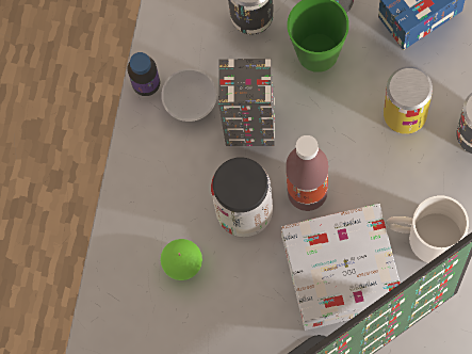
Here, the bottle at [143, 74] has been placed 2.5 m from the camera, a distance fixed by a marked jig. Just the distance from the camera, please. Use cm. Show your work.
Depth ≈ 250.0 cm (given)
No estimate is needed, so the answer is 250.0 cm.
